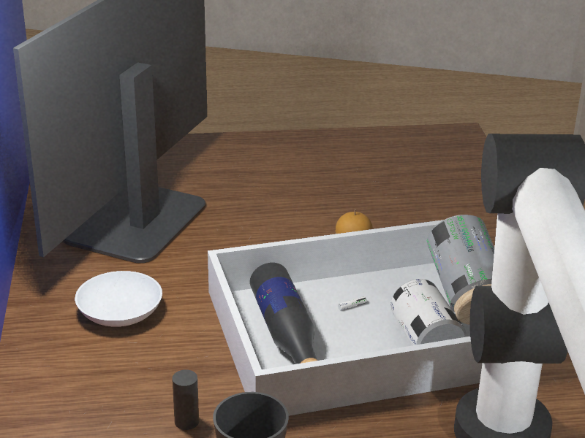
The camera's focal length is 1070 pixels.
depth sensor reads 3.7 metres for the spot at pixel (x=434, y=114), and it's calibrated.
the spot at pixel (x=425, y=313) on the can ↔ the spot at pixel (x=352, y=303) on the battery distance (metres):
0.15
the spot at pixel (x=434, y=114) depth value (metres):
3.7
